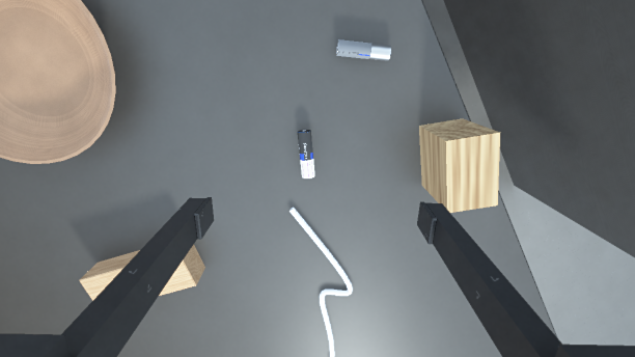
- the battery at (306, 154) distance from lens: 33 cm
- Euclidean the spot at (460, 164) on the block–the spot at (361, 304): 23 cm
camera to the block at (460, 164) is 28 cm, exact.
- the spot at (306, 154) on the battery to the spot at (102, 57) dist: 21 cm
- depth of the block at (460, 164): 28 cm
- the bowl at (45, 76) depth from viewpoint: 31 cm
